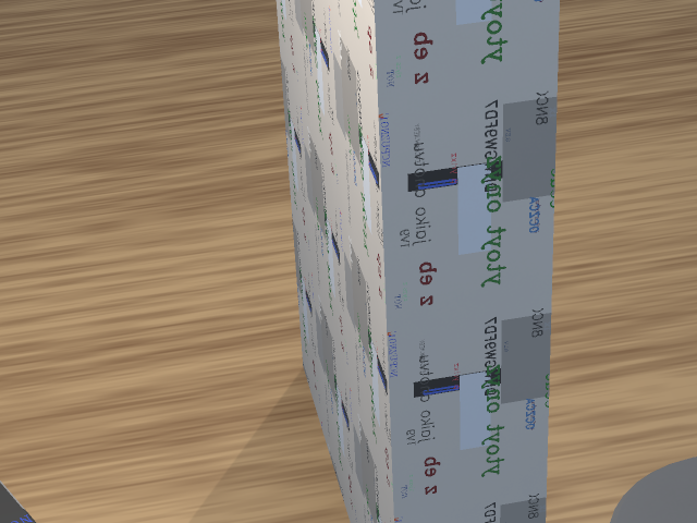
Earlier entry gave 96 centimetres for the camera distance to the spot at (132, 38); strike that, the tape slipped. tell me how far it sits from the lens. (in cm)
108.5 centimetres

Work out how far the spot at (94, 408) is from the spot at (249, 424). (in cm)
7.2 centimetres

